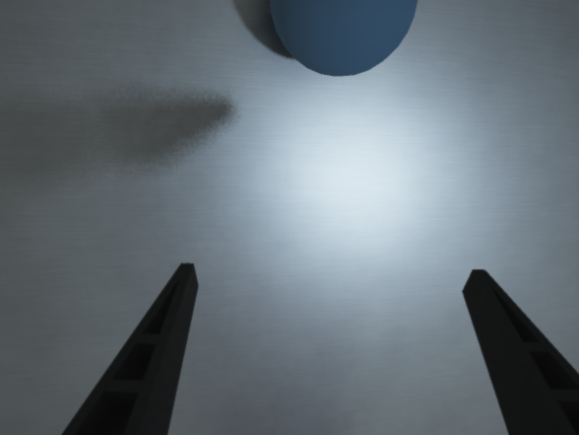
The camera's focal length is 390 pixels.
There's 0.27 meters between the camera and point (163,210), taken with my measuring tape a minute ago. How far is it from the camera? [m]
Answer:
0.27
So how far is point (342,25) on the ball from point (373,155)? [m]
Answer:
0.118
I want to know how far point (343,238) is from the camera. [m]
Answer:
0.303
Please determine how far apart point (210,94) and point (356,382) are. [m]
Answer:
0.277
